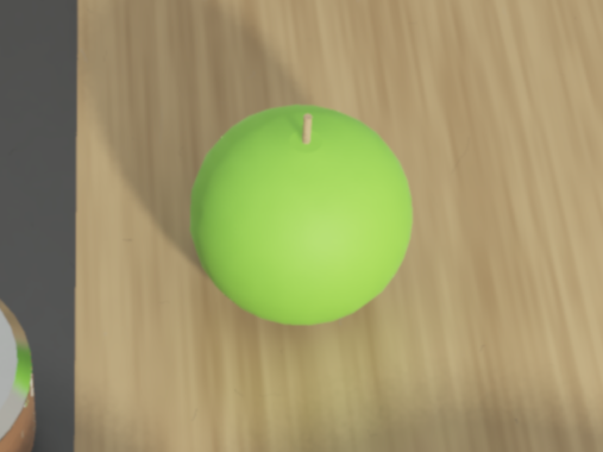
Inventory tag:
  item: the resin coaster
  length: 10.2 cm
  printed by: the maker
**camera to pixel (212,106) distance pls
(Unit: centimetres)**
~75.3 cm

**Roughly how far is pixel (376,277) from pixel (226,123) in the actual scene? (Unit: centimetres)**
~11.4 cm

